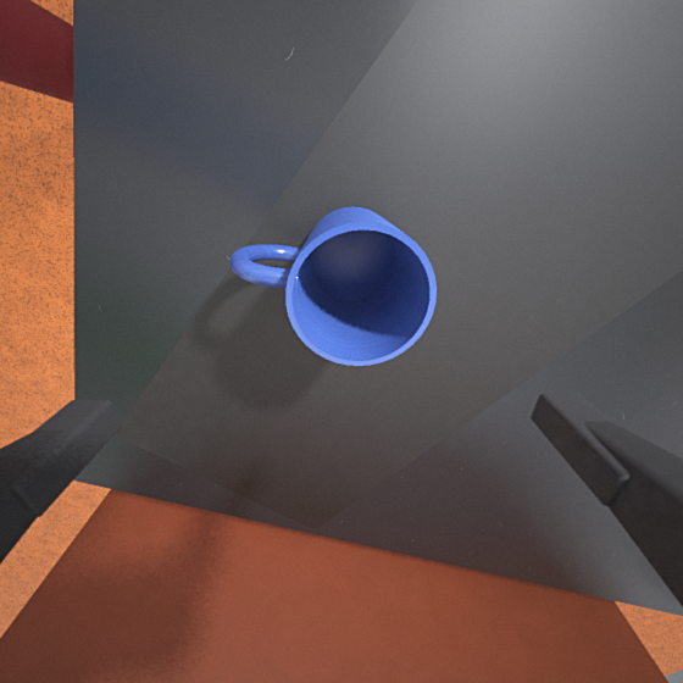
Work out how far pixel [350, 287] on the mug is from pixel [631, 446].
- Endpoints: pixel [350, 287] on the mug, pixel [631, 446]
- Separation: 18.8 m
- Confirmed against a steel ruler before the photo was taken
Roughly 18.8 centimetres. The 18.8 m figure must have the wrong number or unit.
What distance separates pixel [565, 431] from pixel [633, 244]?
about 24.5 centimetres
